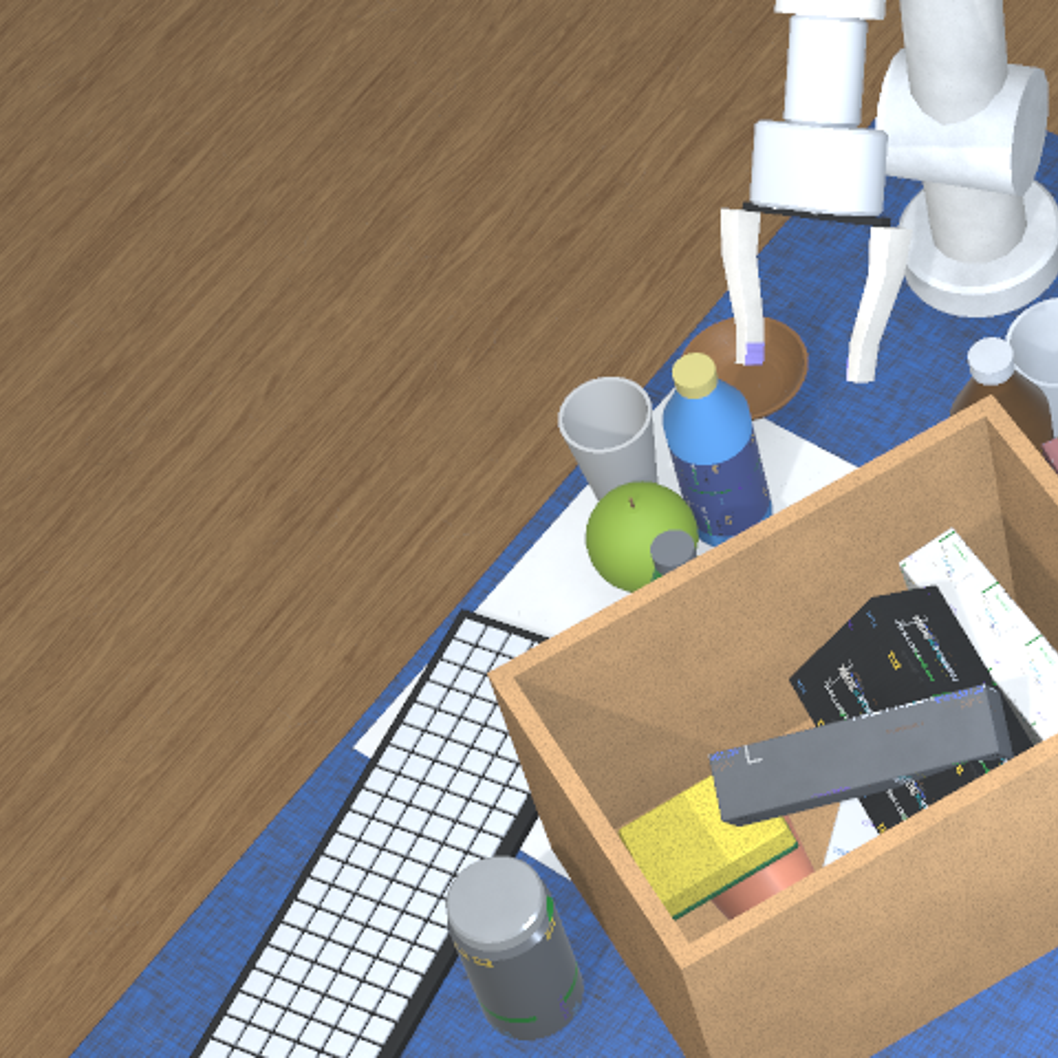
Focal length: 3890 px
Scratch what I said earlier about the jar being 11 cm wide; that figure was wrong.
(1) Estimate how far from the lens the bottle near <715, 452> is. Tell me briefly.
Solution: 269 cm, roughly.
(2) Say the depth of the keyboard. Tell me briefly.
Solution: Roughly 265 cm.
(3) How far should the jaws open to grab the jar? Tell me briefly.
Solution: My estimate is 7 cm.
